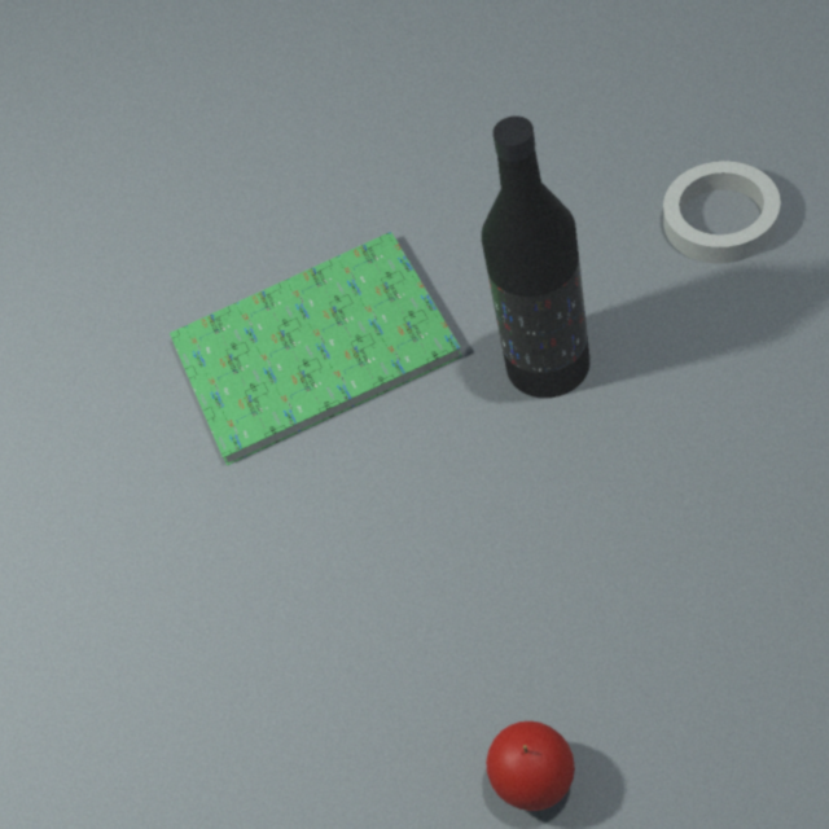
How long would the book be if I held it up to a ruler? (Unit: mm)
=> 240
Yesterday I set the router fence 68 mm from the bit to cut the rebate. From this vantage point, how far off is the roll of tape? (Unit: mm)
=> 1338
